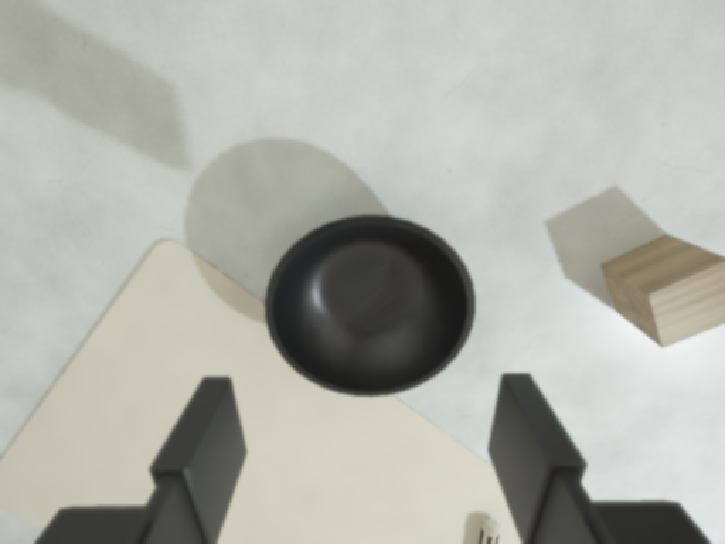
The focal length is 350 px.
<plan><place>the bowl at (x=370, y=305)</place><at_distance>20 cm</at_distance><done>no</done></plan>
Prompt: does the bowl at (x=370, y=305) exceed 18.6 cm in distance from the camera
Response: No

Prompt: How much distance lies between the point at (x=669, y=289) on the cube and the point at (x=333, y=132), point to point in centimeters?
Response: 14 cm

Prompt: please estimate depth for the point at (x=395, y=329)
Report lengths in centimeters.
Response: 16.4 cm

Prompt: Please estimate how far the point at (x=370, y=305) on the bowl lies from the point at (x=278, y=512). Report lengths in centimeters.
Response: 16.6 cm

